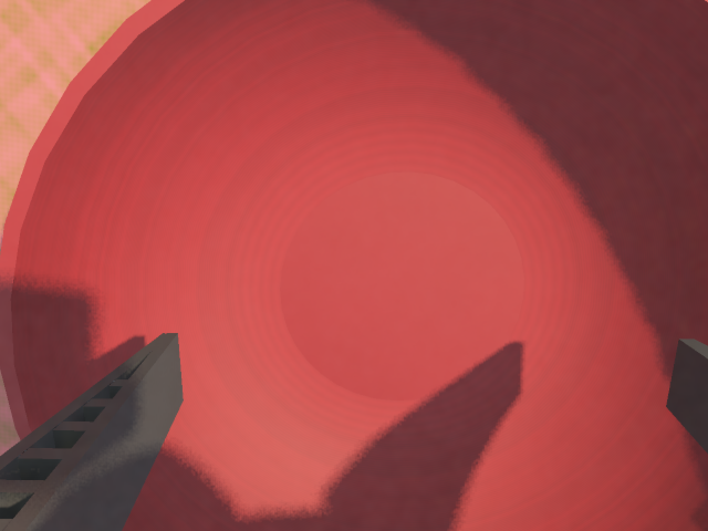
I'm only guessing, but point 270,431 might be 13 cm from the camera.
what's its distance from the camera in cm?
16.9
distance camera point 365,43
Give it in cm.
12.9
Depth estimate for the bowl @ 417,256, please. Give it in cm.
16.1
